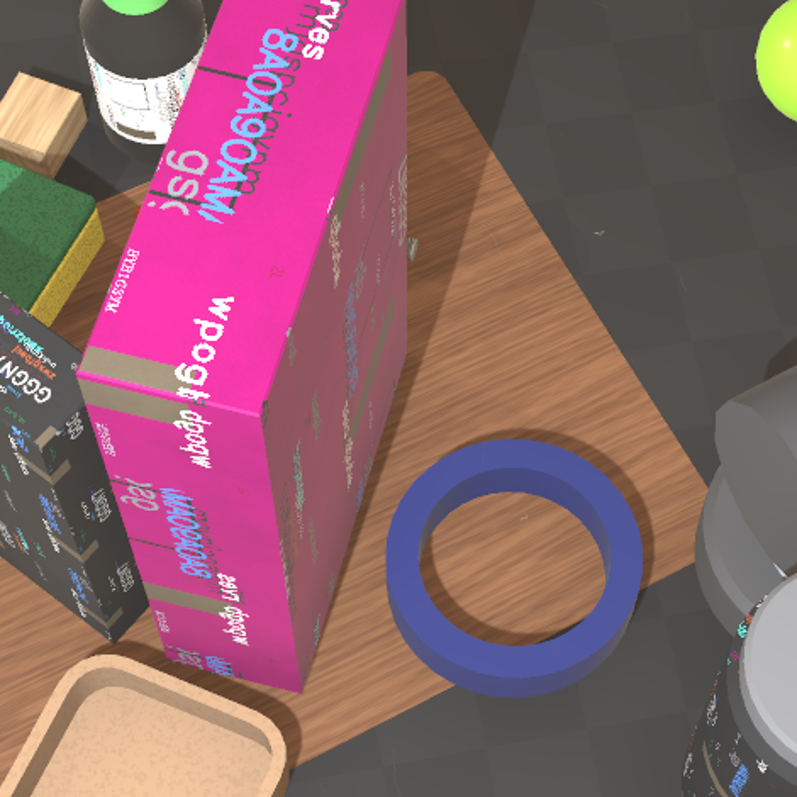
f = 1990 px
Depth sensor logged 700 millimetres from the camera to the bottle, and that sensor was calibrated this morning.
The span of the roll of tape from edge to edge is 87 millimetres.
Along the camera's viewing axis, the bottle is 700 millimetres out.
